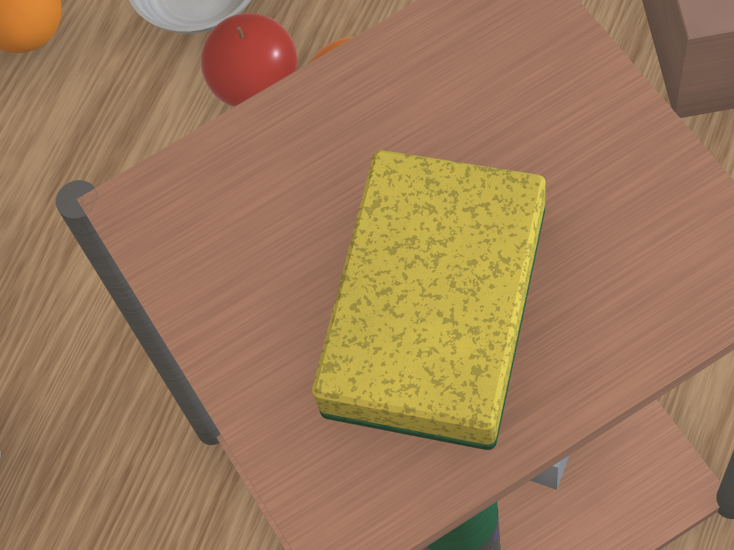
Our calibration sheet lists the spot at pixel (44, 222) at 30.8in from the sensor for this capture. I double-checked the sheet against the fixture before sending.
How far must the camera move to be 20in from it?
10.8in

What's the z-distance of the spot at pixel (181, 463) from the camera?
28.4in

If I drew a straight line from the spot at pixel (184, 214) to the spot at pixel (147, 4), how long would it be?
13.7in

